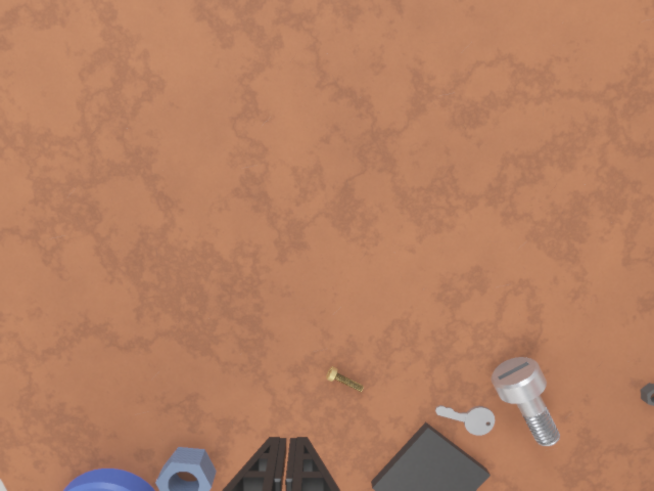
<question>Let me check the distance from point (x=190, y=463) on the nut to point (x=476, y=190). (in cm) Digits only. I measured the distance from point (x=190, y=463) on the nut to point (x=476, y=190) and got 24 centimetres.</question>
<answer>24</answer>
